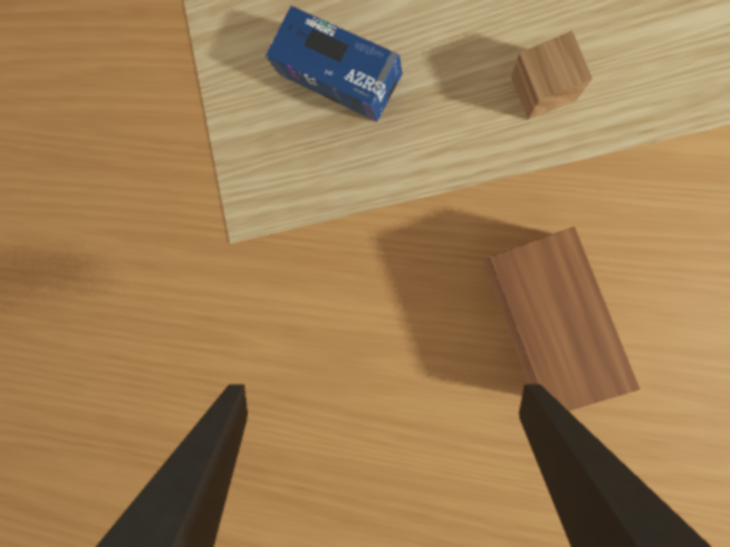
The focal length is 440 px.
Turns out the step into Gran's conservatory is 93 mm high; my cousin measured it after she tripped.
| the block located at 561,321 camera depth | 208 mm |
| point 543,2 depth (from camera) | 244 mm |
